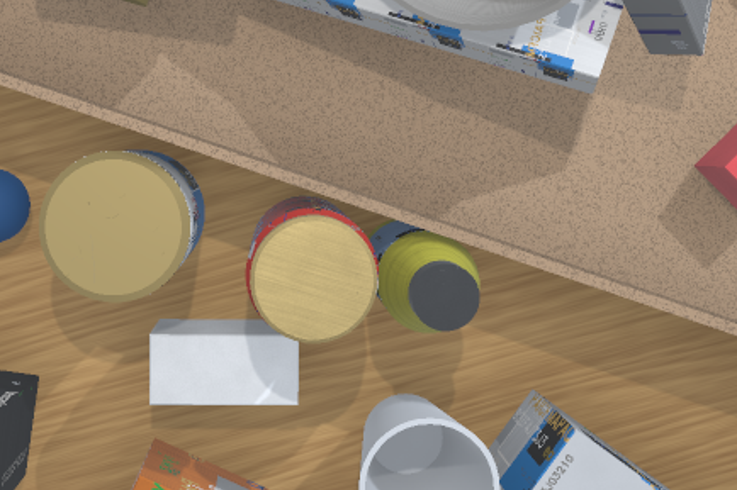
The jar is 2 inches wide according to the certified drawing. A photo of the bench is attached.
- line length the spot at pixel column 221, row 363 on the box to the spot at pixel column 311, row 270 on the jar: 3.8 inches
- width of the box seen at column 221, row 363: 1.5 inches
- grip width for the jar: 2 inches
